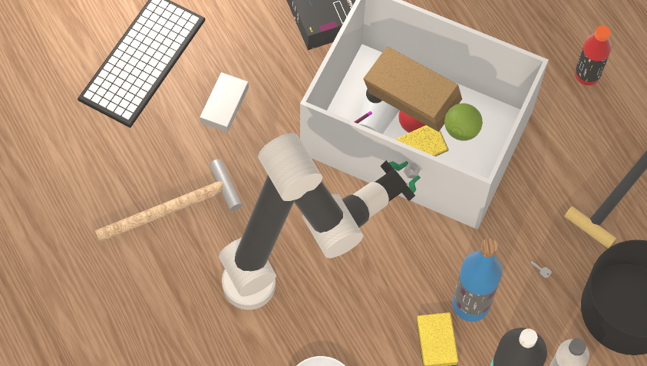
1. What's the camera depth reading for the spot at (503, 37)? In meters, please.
Around 3.17 meters.
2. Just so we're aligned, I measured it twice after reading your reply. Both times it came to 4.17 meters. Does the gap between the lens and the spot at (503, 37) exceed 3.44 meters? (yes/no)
yes
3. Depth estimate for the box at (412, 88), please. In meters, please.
3.8 meters from the camera.
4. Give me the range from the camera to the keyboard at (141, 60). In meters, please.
The camera is 4.1 meters from the keyboard at (141, 60).
